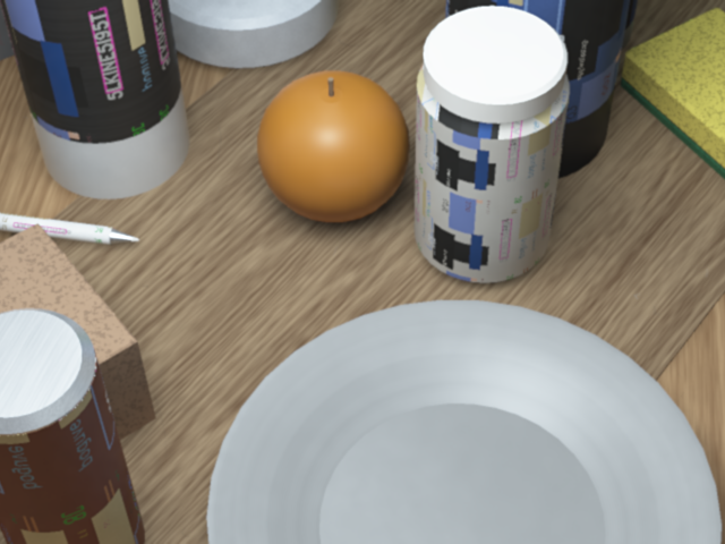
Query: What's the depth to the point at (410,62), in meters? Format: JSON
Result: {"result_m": 0.773}
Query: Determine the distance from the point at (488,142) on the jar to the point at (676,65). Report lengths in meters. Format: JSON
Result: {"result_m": 0.186}
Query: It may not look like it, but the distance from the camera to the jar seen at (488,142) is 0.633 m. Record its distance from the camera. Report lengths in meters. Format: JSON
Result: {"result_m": 0.633}
